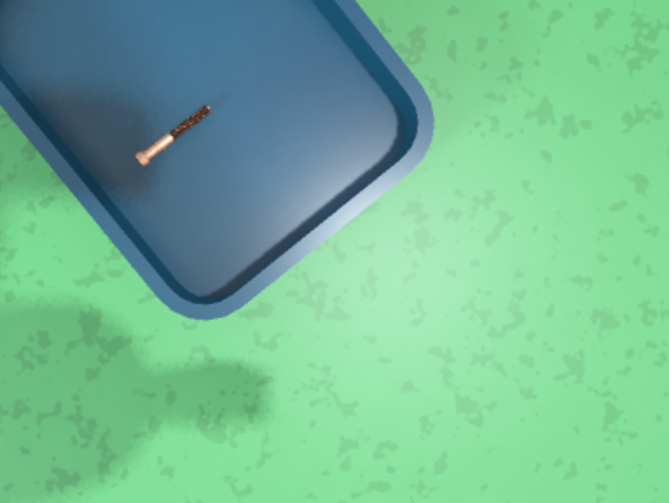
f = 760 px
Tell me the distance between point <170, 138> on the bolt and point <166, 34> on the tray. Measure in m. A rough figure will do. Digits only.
0.04
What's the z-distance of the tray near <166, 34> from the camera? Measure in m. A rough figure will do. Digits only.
0.32
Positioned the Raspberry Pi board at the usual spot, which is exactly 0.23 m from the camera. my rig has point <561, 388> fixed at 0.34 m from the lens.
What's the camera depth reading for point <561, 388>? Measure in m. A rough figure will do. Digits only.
0.34
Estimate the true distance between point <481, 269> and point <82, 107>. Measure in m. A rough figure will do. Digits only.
0.19
